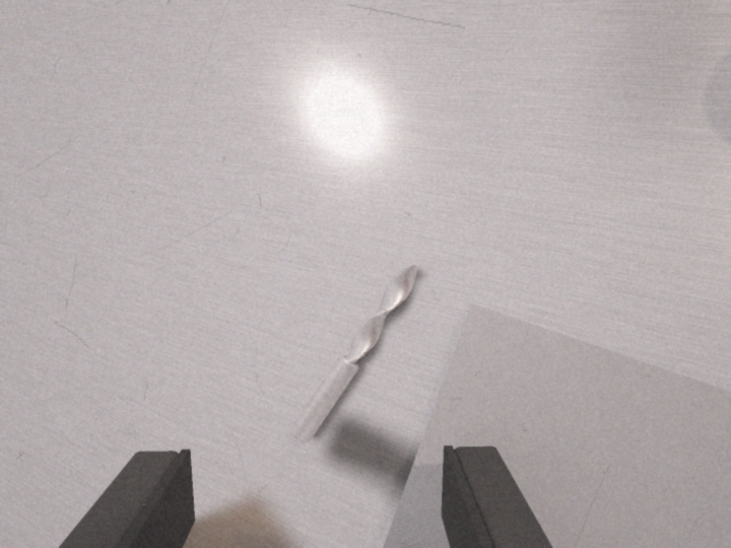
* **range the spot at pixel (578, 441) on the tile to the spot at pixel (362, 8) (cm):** 17.5
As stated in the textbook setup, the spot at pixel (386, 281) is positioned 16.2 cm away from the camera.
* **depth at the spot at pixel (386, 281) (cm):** 16.2
